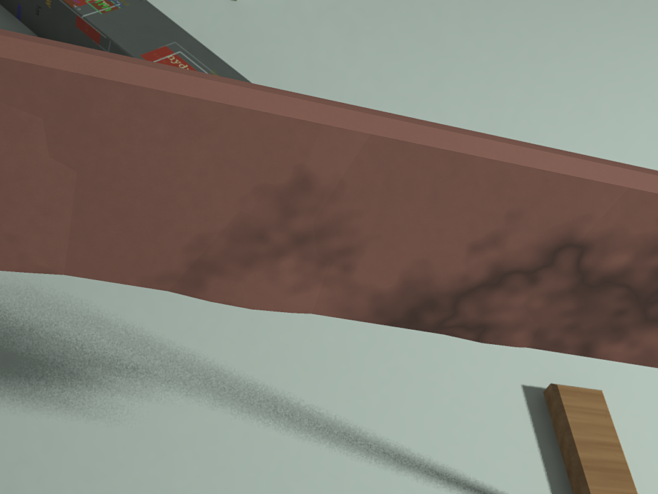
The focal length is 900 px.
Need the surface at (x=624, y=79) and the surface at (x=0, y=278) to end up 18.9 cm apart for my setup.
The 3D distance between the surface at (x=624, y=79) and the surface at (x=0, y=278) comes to 53 cm.
